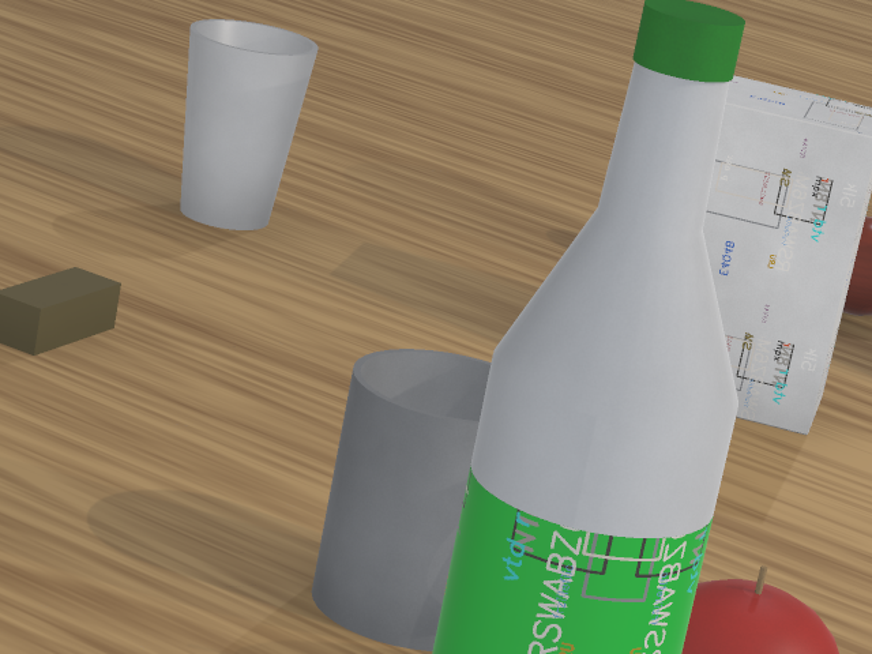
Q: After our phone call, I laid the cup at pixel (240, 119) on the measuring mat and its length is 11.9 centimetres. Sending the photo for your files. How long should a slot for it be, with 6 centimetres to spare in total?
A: 17.9 centimetres
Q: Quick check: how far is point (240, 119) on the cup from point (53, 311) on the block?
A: 25.3 centimetres
